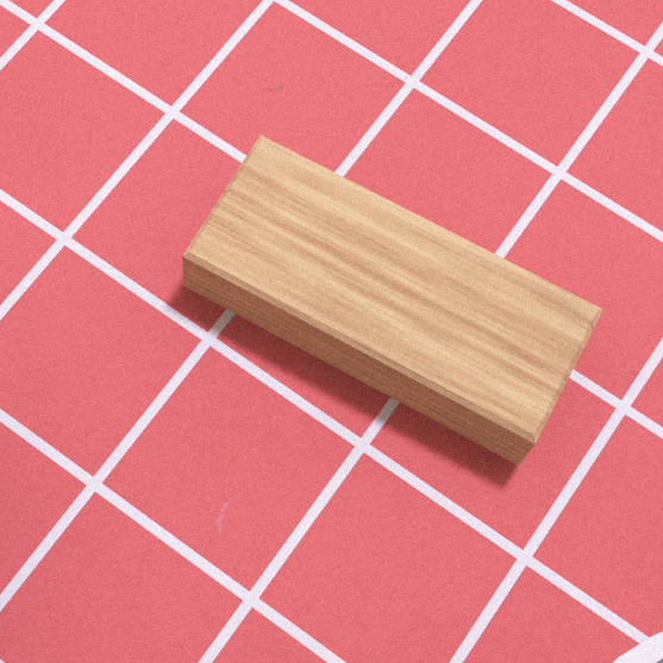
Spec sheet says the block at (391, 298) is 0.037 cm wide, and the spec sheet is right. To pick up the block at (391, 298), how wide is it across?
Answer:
Roughly 0.037 m. The 0.037 cm figure must have the wrong number or unit.
